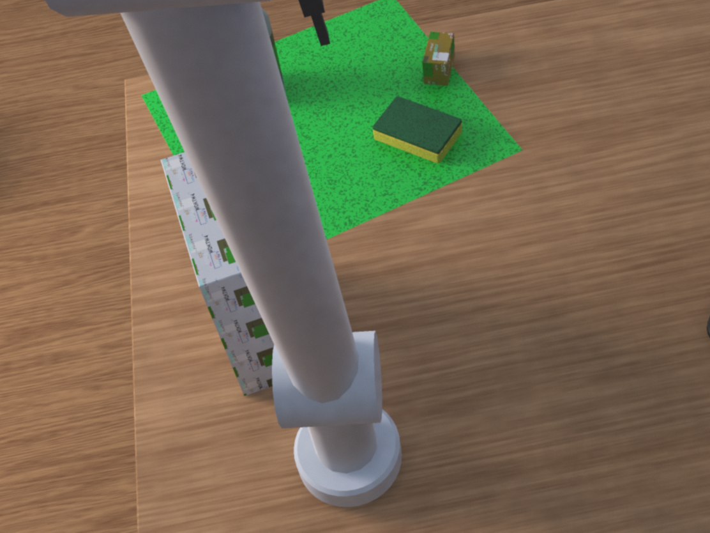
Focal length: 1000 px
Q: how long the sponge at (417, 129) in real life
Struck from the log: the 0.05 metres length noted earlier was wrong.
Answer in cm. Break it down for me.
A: Distance from the camera ≈ 129.0 cm
Edges: (381, 115), (454, 142)
Size in pixels = √((454 - 381)² + (142 - 115)²) = 78 px
Actual size = distance from the camera · size in pixels / focal length = 129.0 · 78 / 1000 = 10.1 cm
